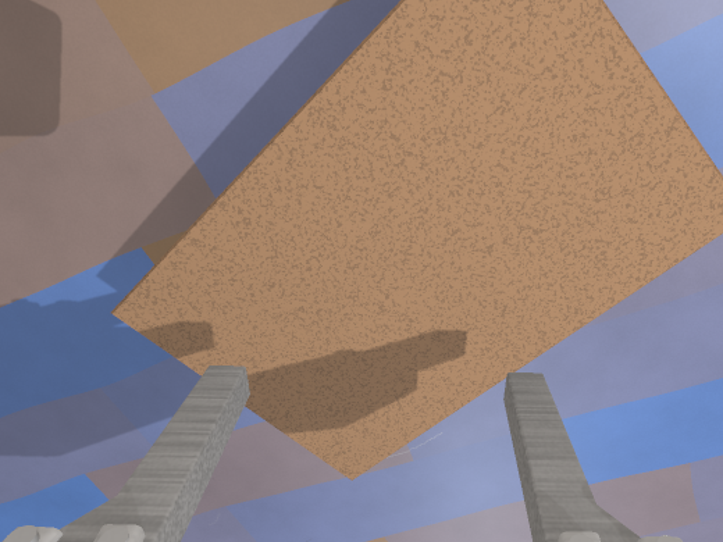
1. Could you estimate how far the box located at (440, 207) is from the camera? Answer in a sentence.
It's 13.6 centimeters away.
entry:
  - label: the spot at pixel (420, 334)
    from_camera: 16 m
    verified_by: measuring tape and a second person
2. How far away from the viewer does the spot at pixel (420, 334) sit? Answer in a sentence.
That 16 m doesn't fit this picture. I'd estimate 15.8 centimeters.
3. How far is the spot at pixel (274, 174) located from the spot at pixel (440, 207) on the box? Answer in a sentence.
I get 4.6 centimeters.
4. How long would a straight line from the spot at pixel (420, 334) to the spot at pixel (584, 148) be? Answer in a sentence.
The distance is about 7.5 centimeters.
